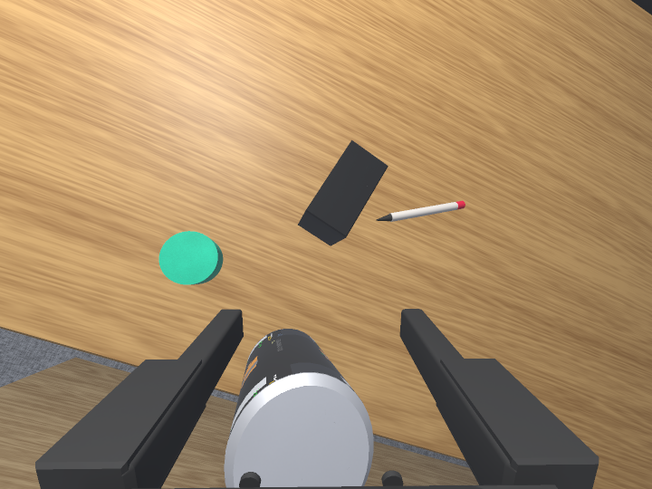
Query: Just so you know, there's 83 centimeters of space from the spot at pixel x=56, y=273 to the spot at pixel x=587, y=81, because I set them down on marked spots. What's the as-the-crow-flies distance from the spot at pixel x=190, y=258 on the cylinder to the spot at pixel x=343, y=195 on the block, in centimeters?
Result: 16.2
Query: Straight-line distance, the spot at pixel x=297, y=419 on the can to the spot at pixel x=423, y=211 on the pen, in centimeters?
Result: 28.1
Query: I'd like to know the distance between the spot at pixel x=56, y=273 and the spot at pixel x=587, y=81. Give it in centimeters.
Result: 83
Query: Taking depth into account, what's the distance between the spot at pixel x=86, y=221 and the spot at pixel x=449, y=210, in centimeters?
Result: 42.2
